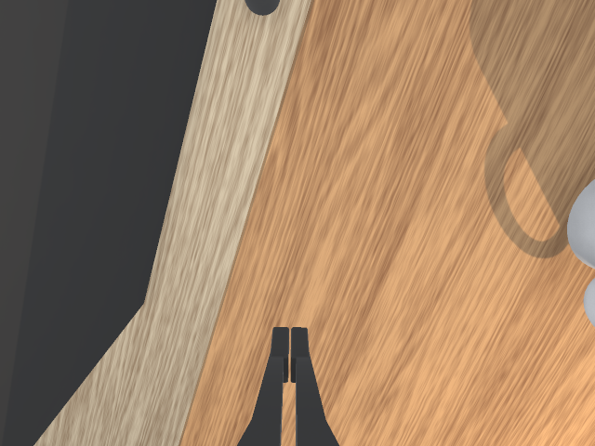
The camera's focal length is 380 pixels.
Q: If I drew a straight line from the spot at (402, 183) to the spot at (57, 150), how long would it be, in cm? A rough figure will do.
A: Roughly 41 cm
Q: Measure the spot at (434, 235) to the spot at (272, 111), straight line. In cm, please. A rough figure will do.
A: Roughly 82 cm
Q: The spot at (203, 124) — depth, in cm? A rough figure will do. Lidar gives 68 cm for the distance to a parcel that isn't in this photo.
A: Roughly 103 cm
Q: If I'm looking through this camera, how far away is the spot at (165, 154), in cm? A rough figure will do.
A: Roughly 92 cm
